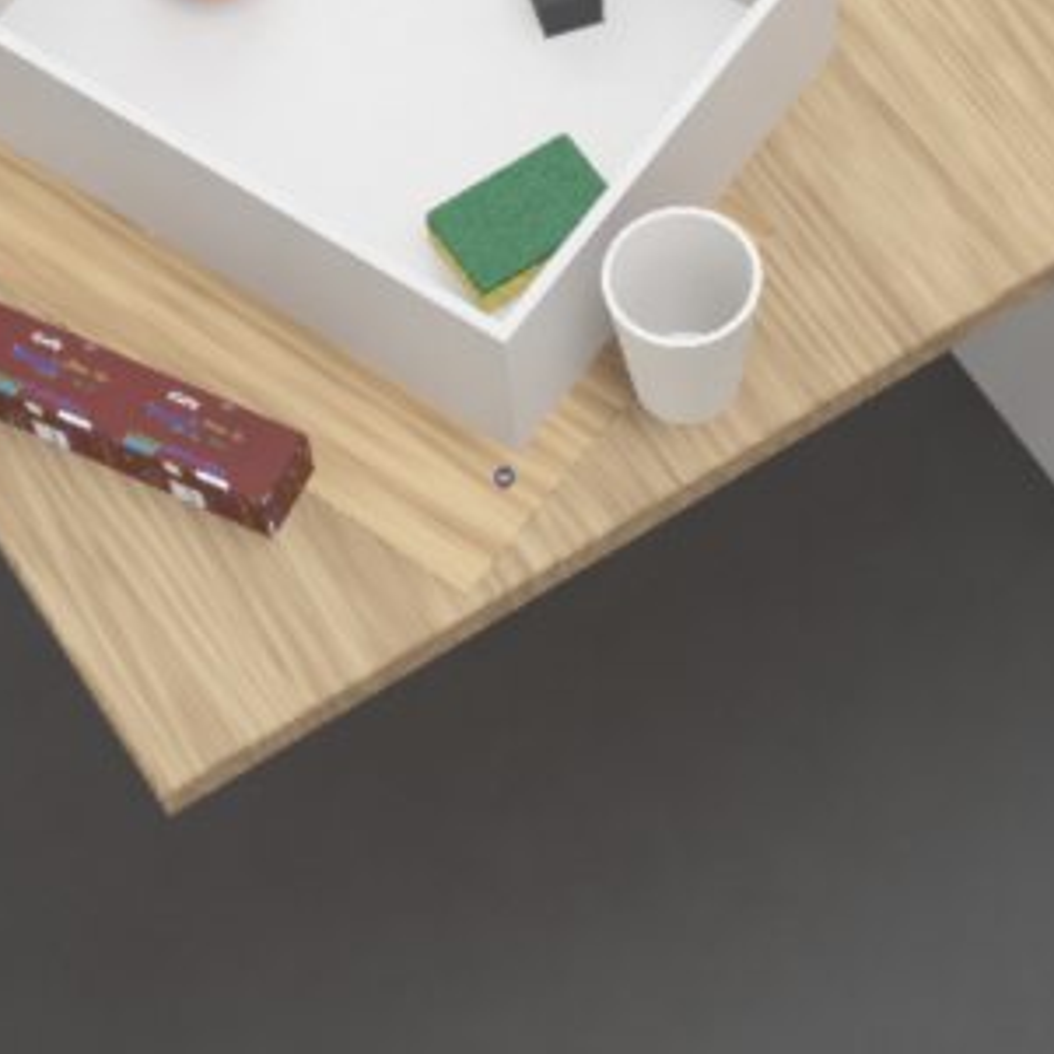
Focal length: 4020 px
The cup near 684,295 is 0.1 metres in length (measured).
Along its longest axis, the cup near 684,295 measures 0.1 metres.
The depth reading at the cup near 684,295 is 1.82 metres.
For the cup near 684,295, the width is 0.06 metres.
